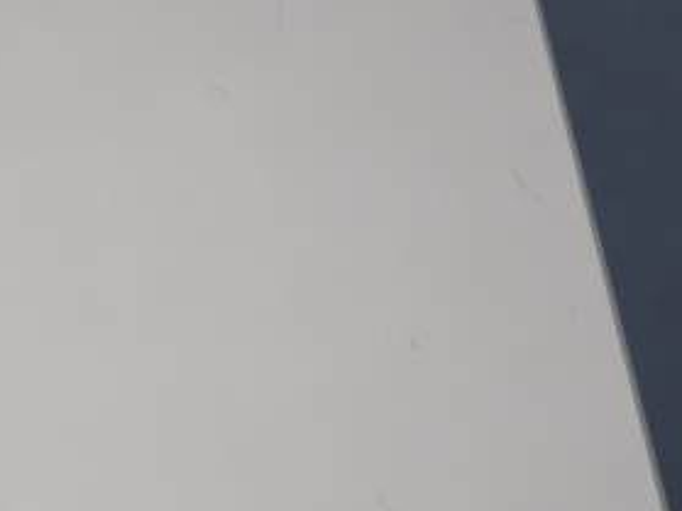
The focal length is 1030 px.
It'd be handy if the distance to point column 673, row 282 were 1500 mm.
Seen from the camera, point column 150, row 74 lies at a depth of 219 mm.
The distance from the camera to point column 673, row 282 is 1227 mm.
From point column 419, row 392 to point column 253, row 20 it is 90 mm.
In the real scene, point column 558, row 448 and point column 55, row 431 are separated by 92 mm, point to point.
